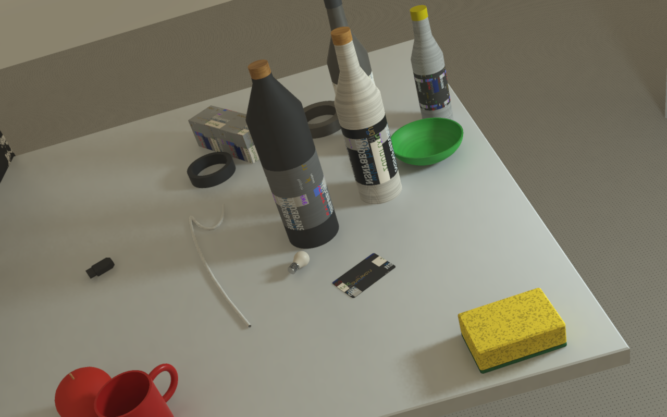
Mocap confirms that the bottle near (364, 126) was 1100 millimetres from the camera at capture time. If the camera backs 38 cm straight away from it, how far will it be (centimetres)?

148 cm

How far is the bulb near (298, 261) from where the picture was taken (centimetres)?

108.6 cm

